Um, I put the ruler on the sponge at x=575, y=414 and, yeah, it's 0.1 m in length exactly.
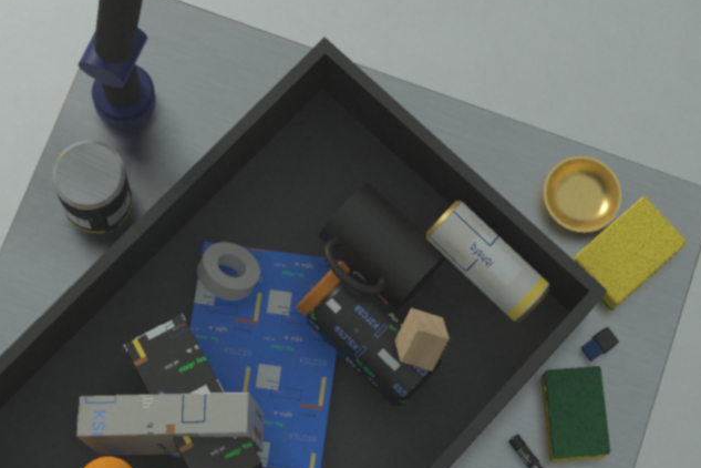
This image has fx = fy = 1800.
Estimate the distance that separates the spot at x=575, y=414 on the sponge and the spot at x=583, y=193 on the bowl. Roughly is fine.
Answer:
0.3 m.
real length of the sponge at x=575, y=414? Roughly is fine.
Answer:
0.1 m.
